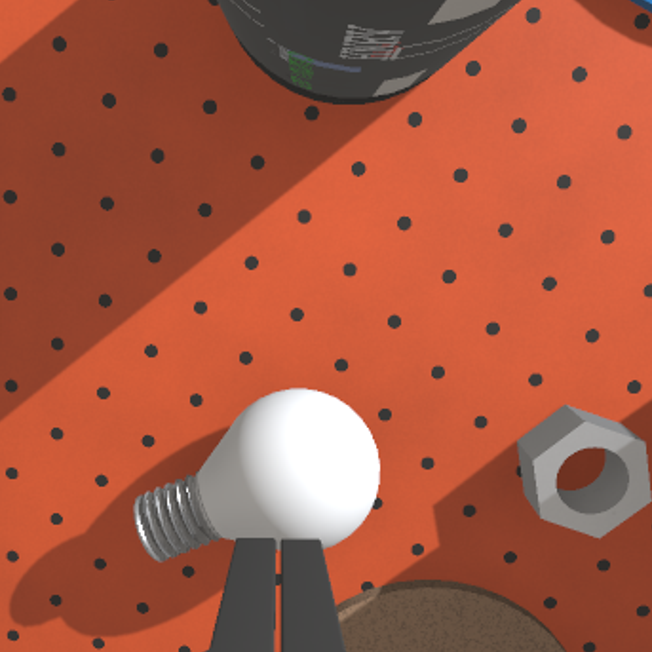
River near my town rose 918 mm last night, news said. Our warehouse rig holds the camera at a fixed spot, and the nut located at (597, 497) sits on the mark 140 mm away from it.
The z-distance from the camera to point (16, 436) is 140 mm.
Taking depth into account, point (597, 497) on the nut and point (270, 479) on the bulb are 65 mm apart.
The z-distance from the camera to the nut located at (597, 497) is 140 mm.
